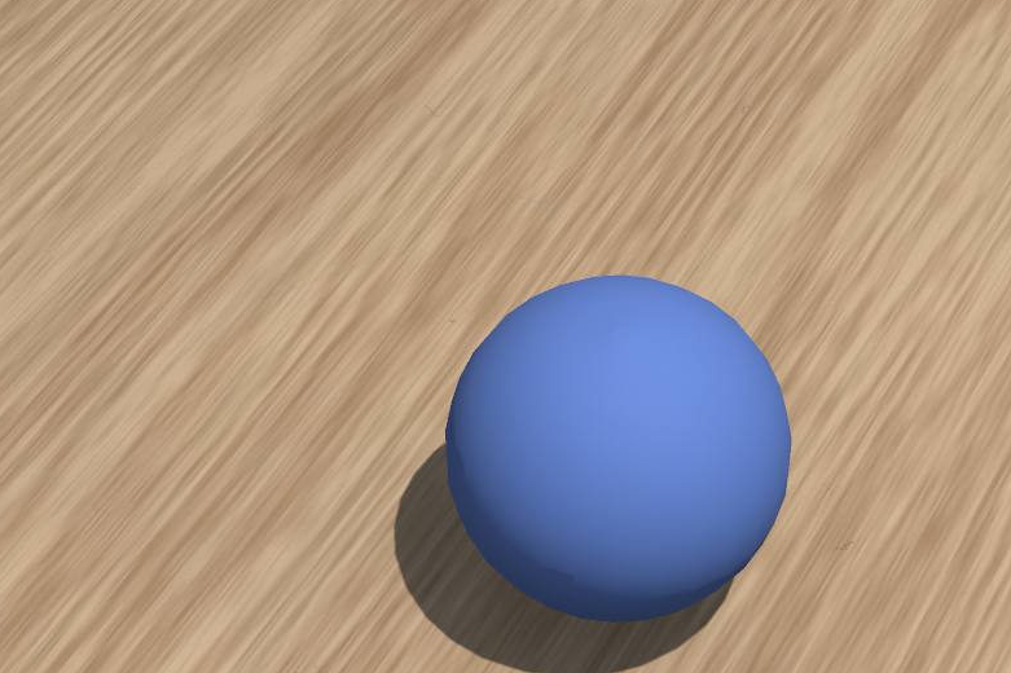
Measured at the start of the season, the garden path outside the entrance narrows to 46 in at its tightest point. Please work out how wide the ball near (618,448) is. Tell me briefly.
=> Measured across, the ball near (618,448) comes to 1.8 in.
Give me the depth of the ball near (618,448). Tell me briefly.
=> The camera depth at the ball near (618,448) is 12 in.
